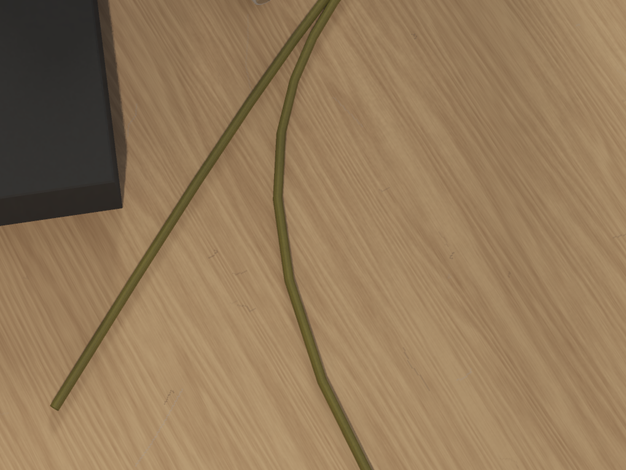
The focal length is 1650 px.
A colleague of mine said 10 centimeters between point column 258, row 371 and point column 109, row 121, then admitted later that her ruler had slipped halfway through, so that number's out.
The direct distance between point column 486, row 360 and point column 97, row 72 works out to 22.2 centimeters.
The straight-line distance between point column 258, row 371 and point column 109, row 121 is 13.6 centimeters.
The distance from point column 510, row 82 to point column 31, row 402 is 27.2 centimeters.
